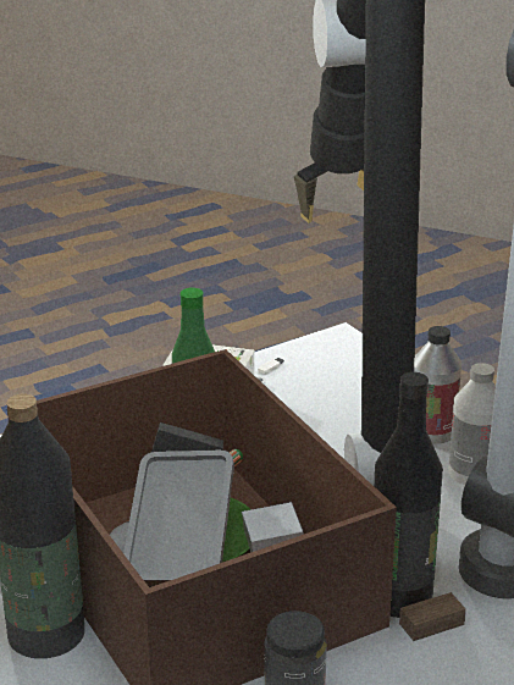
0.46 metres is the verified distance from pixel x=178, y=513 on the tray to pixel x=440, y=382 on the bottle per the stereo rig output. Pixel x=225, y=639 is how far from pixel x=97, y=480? 0.39 metres.
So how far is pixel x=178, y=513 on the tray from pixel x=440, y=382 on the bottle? 0.46 metres.
